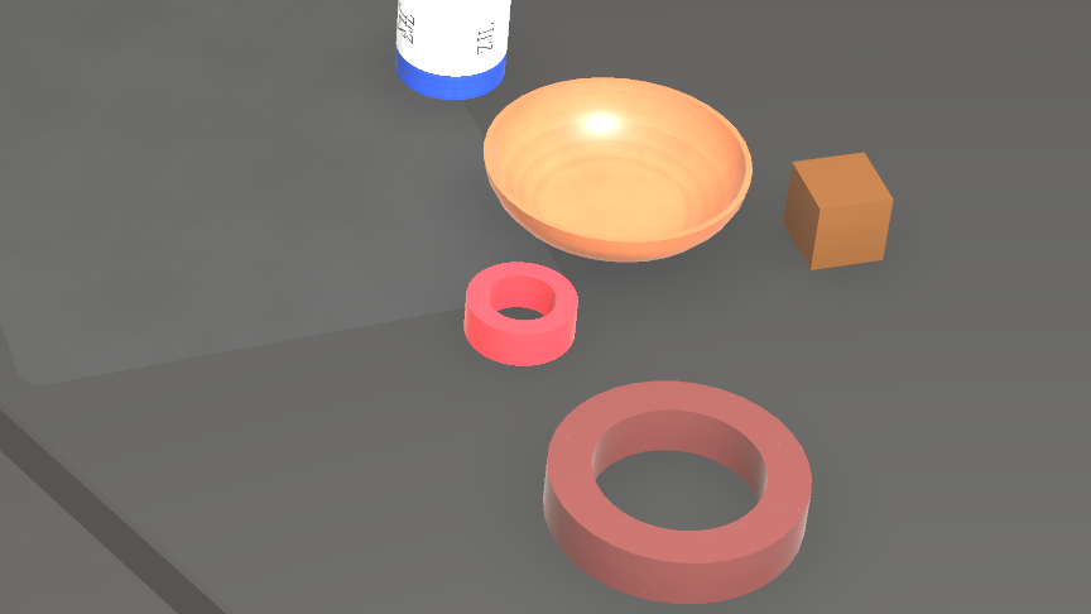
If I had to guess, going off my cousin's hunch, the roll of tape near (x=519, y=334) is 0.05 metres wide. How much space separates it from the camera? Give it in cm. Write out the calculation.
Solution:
Actual size ≈ 5.0 cm
Edges: (465, 309), (574, 319)
Size in the image = √((574 − 465)² + (319 − 309)²) = 109 px
Focal length ≈ 3190 px
Depth = focal length × actual size ÷ size in the image = 3190 × 5.0 ÷ 109 = 146.3 cm
